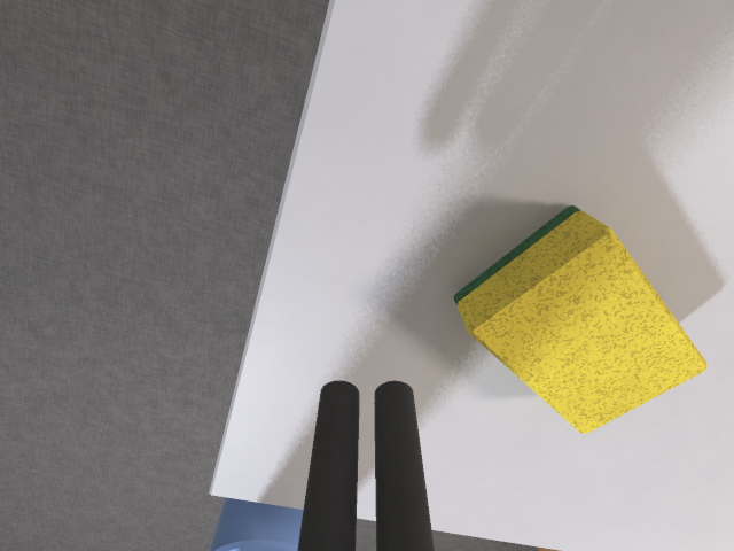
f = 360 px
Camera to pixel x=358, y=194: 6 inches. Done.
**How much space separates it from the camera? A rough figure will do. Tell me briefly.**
The distance between the lens and pixel x=358, y=194 is 6 inches.

